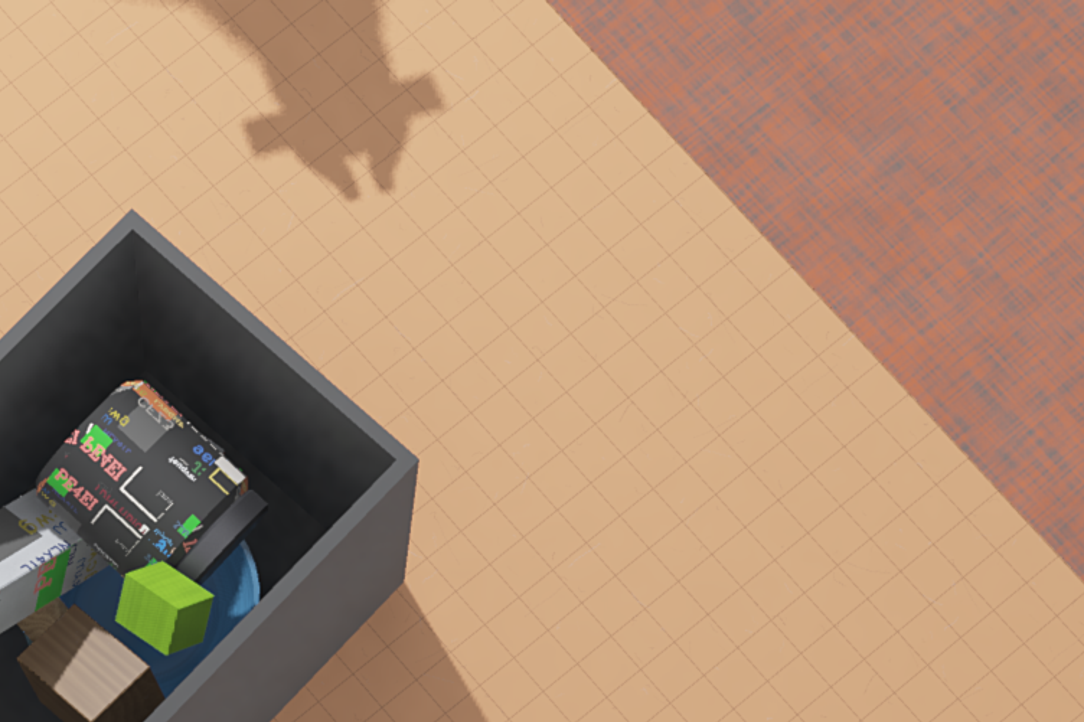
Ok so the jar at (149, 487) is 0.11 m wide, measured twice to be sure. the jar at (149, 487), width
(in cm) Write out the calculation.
Actual span ≈ 11.0 cm (from the question)
There's nothing to calculate: the width is 11.0 cm.
